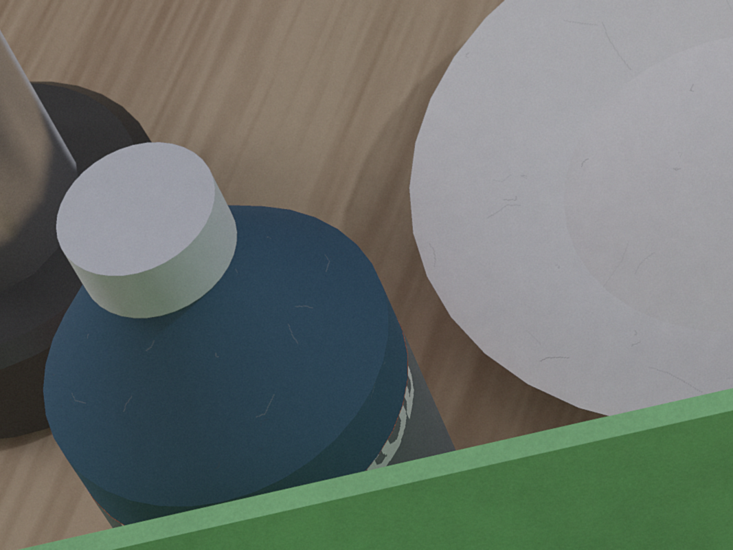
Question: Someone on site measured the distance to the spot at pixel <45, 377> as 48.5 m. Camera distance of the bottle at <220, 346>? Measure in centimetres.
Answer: 45 cm

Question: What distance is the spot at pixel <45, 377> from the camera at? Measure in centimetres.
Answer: That 48.5 m doesn't fit this picture. I'd estimate 48.5 cm.

